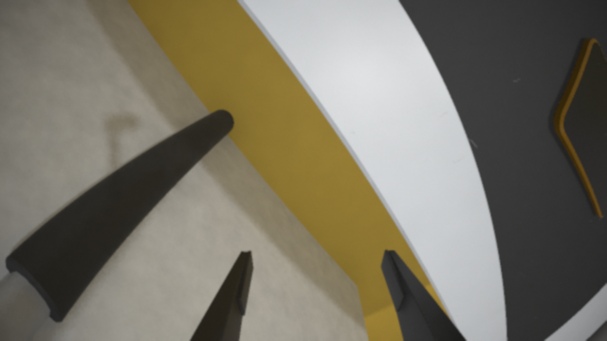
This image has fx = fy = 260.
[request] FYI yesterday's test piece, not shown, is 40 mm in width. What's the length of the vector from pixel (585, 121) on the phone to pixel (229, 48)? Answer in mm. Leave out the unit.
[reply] 875
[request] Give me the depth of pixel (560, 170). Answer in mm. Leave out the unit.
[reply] 114
